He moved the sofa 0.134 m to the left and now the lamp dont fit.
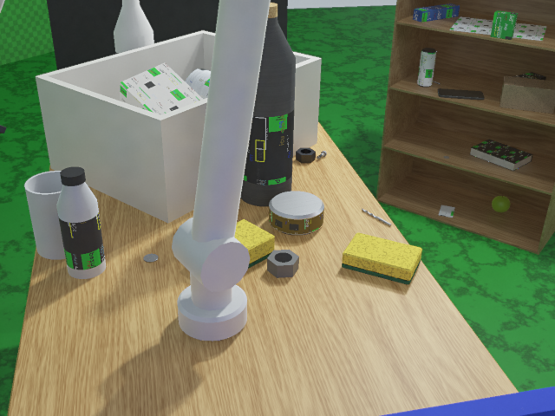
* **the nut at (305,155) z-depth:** 1.199 m
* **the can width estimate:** 0.082 m
